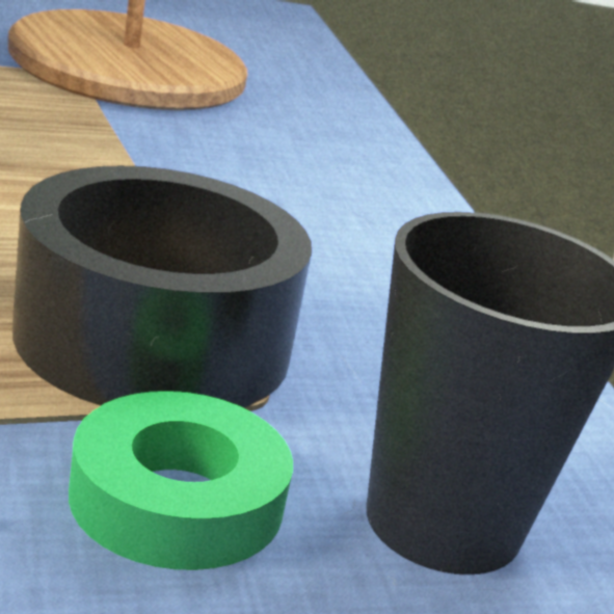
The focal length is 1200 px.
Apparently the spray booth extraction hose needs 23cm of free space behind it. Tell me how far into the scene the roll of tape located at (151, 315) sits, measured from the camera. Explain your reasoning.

True size ≈ 9.6 cm
Edge pixels: (16, 279), (302, 297)
Size in the image = √((302 − 16)² + (297 − 279)²) = 287 px
Distance = focal length × true size / size in the image = 1200 × 9.6 / 287 = 40.1 cm
